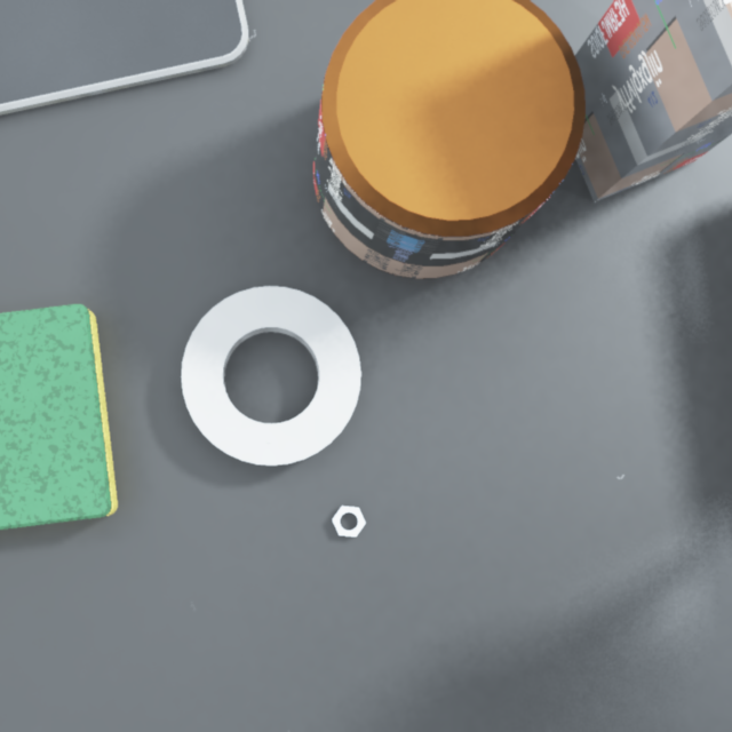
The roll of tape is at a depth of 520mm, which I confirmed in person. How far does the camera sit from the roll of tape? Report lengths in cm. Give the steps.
Distance from the camera = 52.0 cm (given)
So the depth is 52.0 cm.
